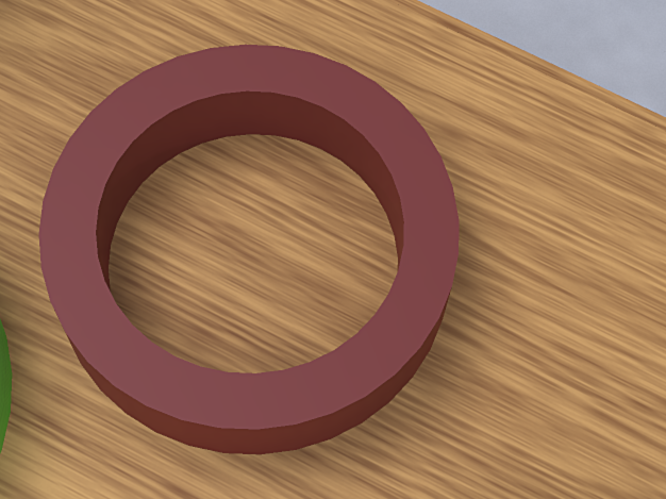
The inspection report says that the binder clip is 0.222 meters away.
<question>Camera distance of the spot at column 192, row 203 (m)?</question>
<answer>about 0.373 meters</answer>
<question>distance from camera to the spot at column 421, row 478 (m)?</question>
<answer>about 0.345 meters</answer>
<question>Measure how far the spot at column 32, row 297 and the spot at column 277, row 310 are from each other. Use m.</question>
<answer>about 0.063 meters</answer>
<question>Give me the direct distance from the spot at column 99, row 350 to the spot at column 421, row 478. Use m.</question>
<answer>about 0.086 meters</answer>
